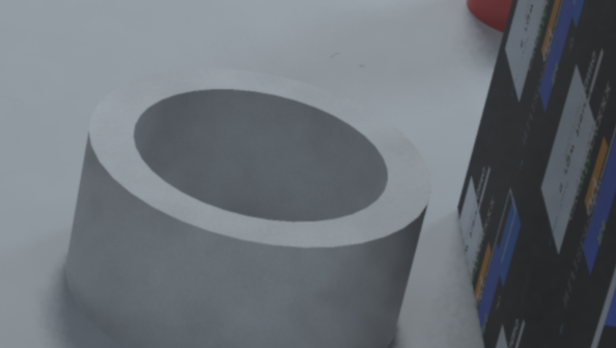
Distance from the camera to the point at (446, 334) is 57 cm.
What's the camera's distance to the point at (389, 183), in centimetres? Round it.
About 55 cm
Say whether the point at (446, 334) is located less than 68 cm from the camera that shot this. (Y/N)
Y
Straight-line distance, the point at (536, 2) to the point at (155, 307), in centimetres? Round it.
About 12 cm
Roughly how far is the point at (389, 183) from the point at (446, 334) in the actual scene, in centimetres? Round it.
About 4 cm
